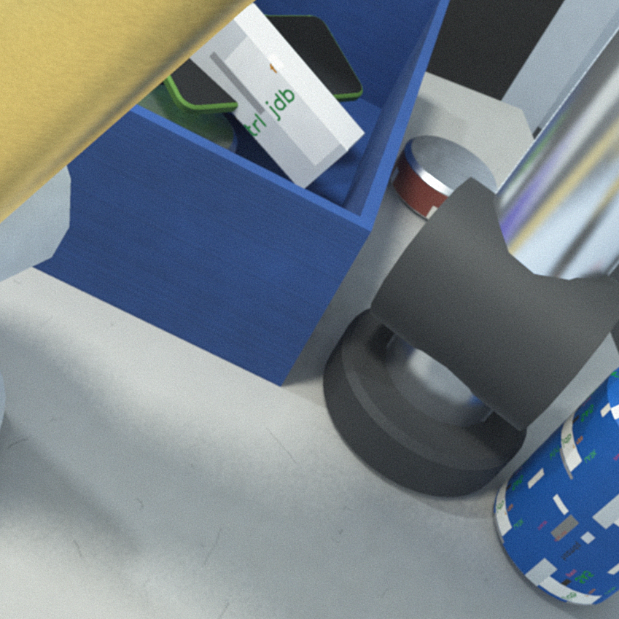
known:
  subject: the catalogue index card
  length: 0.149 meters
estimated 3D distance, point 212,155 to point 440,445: 0.188 meters
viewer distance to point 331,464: 0.432 meters
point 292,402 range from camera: 0.451 meters
